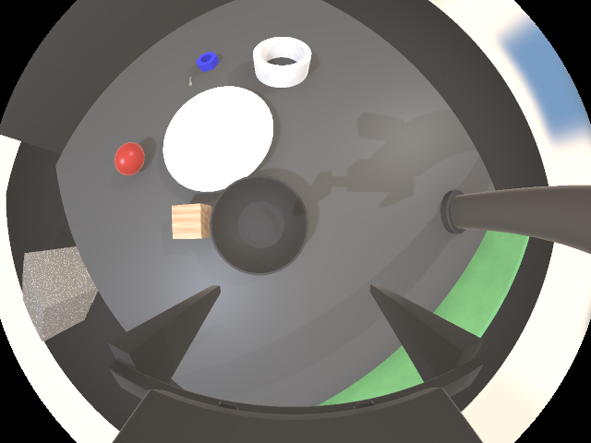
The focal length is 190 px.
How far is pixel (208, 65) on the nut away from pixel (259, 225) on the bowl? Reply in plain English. The distance is about 326 mm.
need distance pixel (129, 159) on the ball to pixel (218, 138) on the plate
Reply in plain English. Straight line: 156 mm.
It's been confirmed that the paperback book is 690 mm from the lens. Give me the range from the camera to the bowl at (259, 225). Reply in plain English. Its depth is about 279 mm.
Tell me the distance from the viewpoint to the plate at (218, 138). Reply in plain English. 273 mm from the camera.
